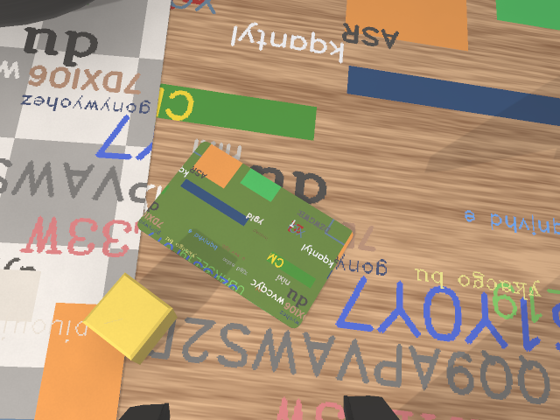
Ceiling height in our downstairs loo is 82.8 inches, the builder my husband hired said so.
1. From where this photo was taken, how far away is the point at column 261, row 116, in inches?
10.2
